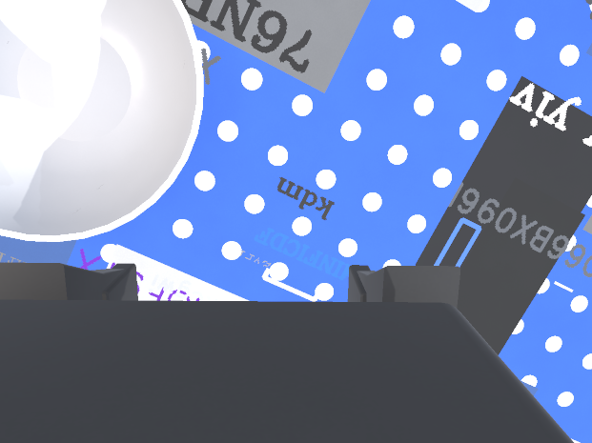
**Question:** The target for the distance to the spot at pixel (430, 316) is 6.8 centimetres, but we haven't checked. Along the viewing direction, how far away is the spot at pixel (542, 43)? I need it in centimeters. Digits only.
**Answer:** 26.1

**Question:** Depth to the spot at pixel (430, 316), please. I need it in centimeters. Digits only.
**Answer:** 8.9

